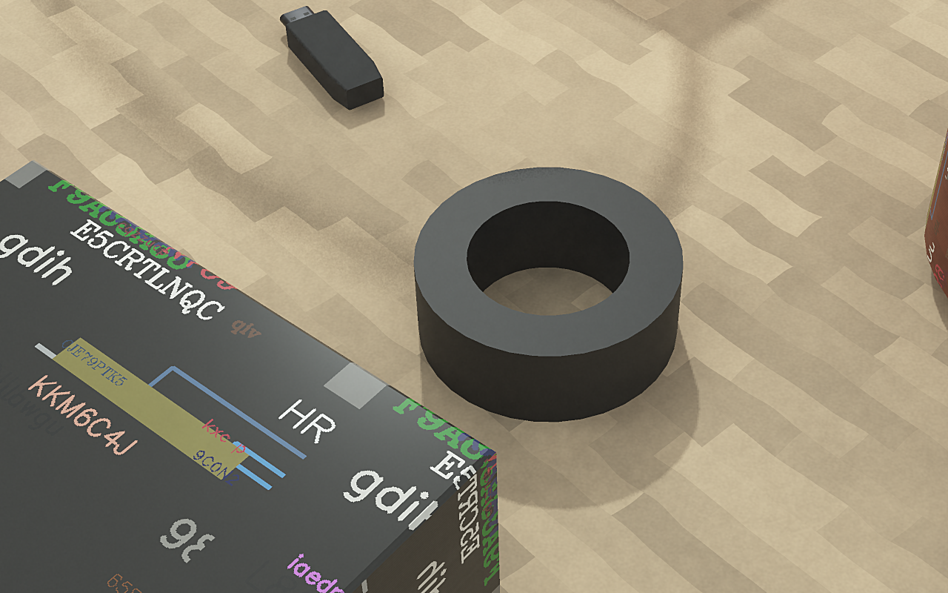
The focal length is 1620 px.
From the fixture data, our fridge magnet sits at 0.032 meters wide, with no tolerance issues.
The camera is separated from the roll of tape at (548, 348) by 0.3 meters.
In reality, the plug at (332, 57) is 0.013 meters wide.
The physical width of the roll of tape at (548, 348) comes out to 0.051 meters.
